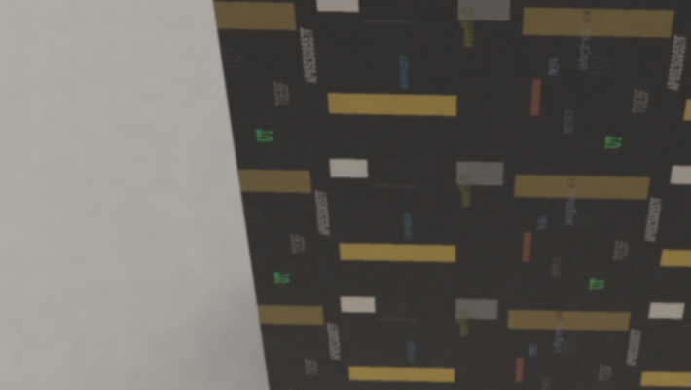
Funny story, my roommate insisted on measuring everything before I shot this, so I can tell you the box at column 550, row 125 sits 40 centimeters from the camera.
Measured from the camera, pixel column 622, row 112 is 39.6 centimeters away.
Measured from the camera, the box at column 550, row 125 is 40 centimeters away.
